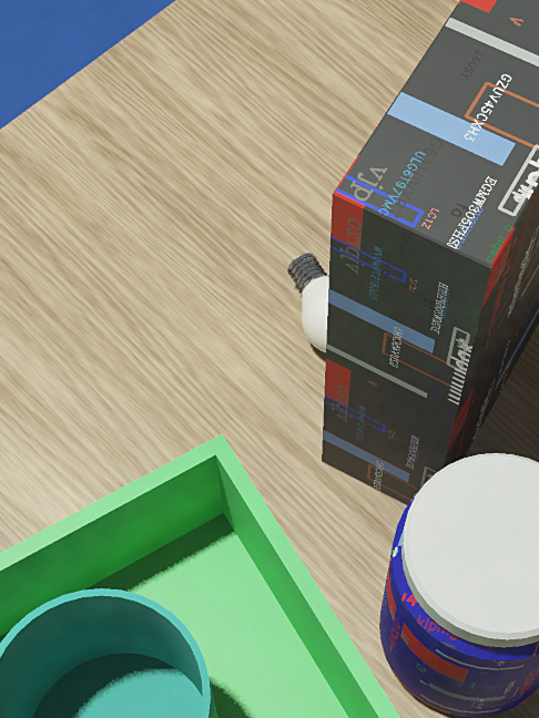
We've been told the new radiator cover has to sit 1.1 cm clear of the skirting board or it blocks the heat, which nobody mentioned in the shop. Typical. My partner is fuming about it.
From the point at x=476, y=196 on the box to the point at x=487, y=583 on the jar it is 15.4 cm.
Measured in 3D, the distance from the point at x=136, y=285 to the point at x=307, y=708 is 24.2 cm.
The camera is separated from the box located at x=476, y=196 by 48.6 cm.
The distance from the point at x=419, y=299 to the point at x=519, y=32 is 10.5 cm.
